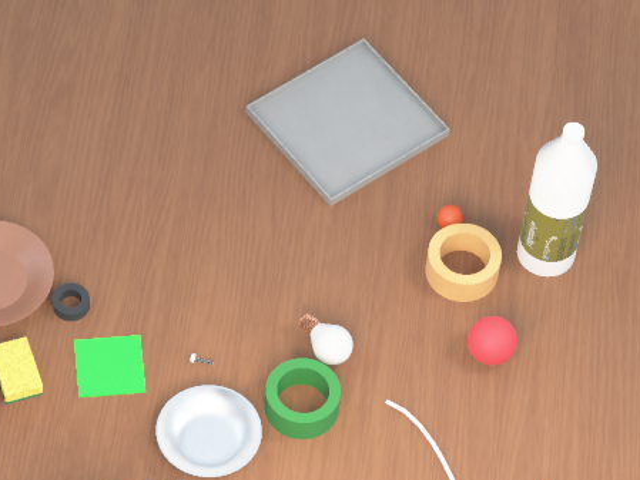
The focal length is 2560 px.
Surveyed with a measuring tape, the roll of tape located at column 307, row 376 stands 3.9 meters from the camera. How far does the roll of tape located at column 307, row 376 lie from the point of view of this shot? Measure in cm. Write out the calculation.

Distance ≈ 390.0 cm (given)
There's nothing to calculate: the depth is 390.0 cm.
